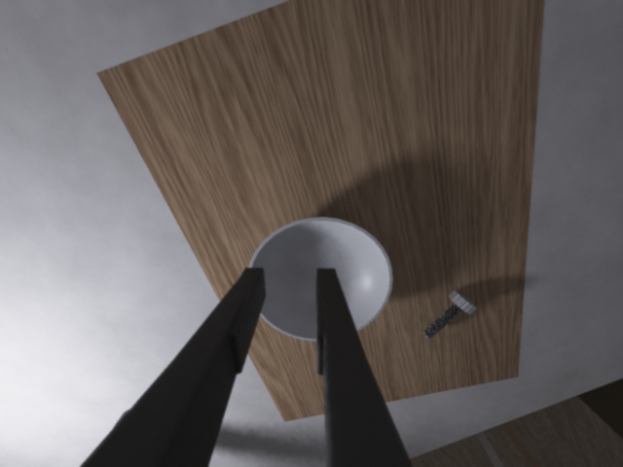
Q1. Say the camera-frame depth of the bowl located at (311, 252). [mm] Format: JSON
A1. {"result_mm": 256}

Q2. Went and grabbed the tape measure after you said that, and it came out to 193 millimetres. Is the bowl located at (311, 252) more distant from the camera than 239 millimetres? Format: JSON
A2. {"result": false}

